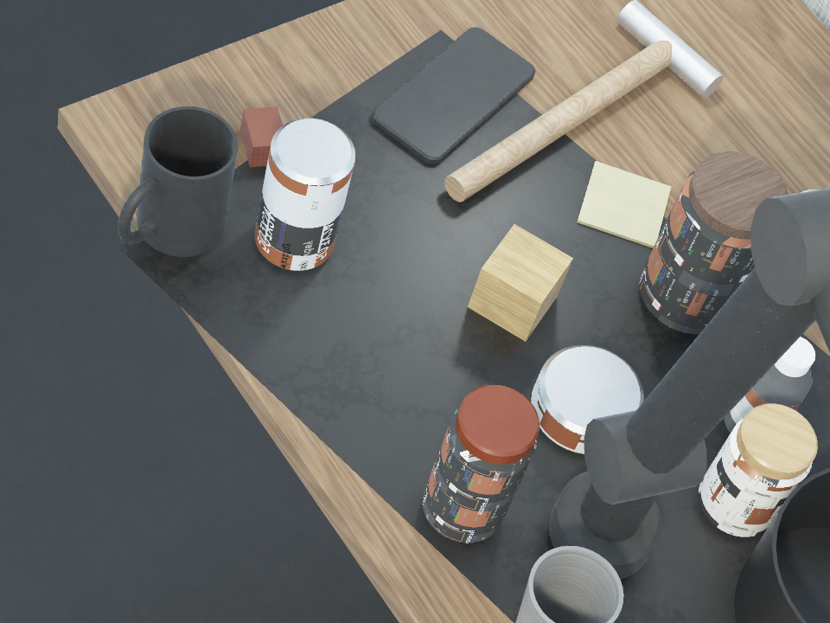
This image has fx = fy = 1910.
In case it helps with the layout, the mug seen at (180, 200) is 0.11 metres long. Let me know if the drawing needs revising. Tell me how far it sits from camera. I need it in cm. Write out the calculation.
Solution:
True size = 11.0 cm (your figure)
Edge pixels: (163, 253), (202, 108)
Apparent size = sqrt((202 - 163)^2 + (253 - 108)^2) = 150 px
Depth = focal length * true size / apparent size = 1910 * 11.0 / 150 = 140.1 cm
